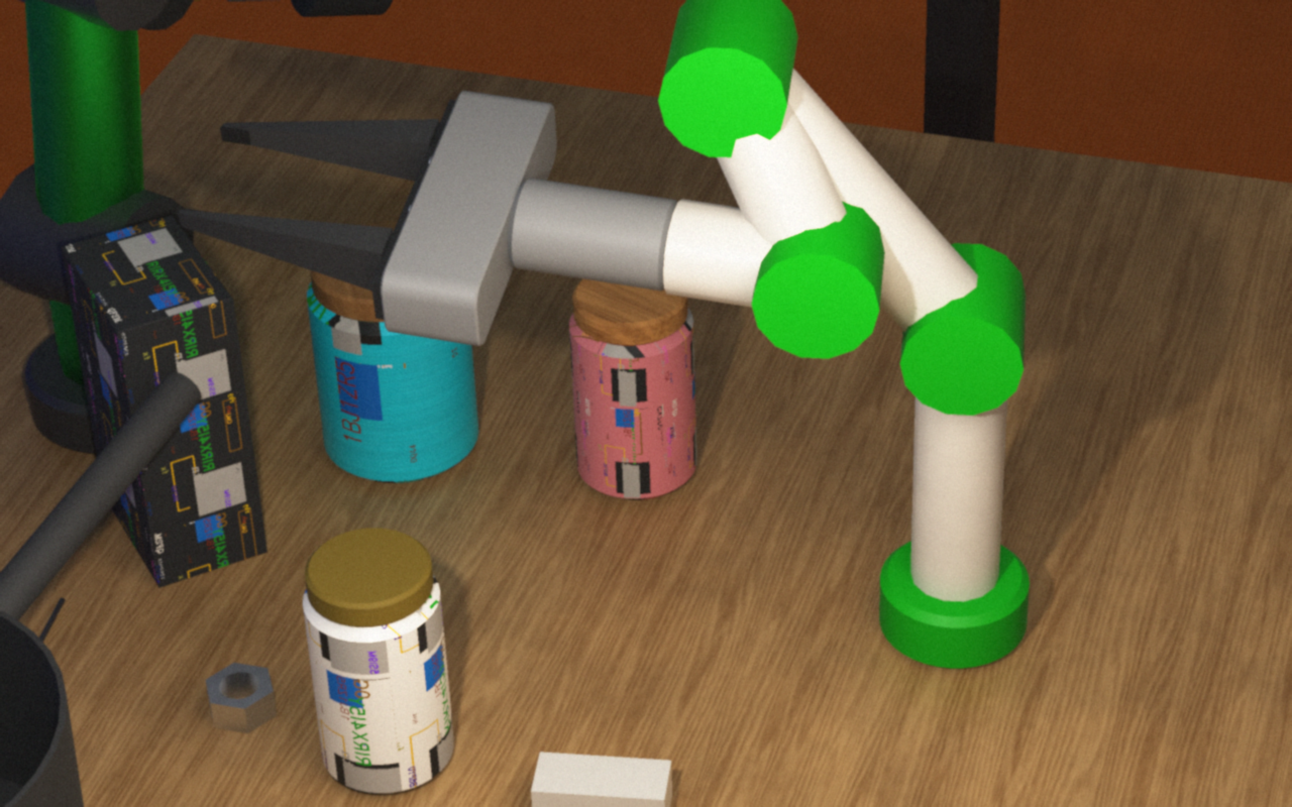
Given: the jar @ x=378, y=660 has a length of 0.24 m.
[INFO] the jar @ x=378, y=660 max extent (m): 0.24
